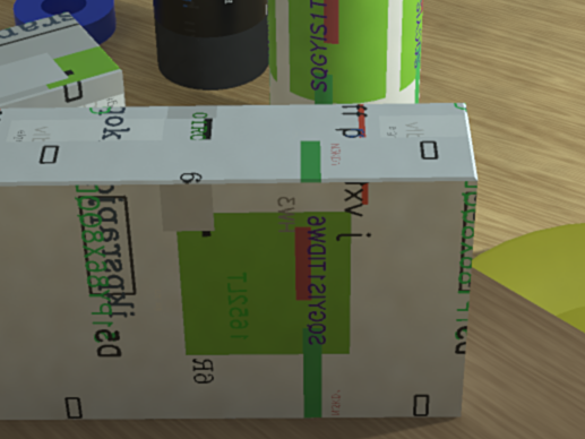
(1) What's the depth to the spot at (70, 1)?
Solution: 1.107 meters
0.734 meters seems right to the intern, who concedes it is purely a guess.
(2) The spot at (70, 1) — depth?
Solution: 1.107 meters
